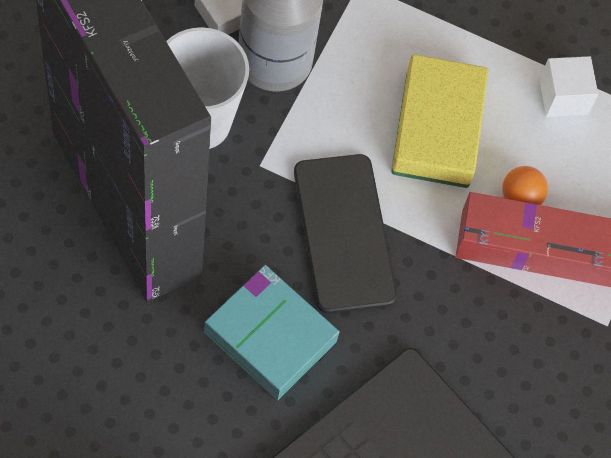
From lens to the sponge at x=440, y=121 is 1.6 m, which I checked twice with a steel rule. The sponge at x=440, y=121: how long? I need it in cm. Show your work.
Distance from the camera: about 160.0 cm (given)
Endpoints: (431, 181), (450, 60)
Span in the image = sqrt((450 - 431)^2 + (181 - 60)^2) = 122 px
Focal length: about 1660 px
True span = distance from the camera * span in the image / focal length = 160.0 * 122 / 1660 = 11.8 cm
